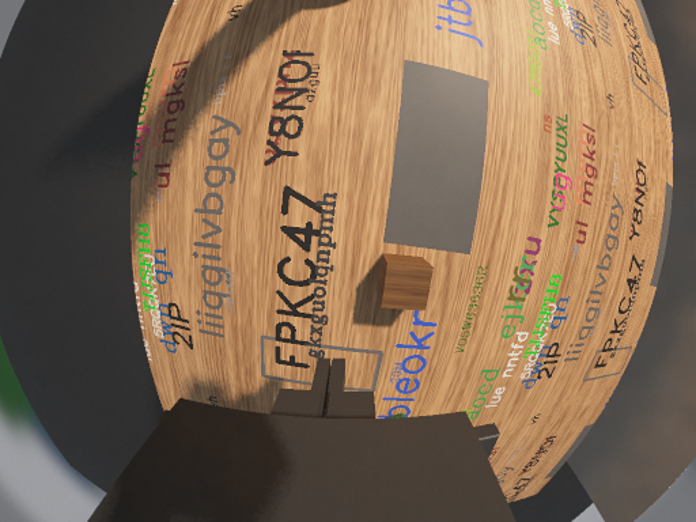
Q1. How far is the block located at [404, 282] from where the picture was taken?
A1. The block located at [404, 282] sits 6.3 inches from the camera.

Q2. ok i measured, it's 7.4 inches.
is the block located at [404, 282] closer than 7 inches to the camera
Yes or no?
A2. No

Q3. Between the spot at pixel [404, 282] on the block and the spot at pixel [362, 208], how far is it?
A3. Taking depth into account, the spot at pixel [404, 282] on the block and the spot at pixel [362, 208] are 2.6 inches apart.

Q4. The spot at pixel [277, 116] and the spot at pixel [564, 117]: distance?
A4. The vector from the spot at pixel [277, 116] to the spot at pixel [564, 117] has a length of 10.7 inches.

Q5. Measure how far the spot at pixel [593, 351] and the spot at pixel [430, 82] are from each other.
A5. A string stretched from the spot at pixel [593, 351] to the spot at pixel [430, 82] would measure 14.8 inches.

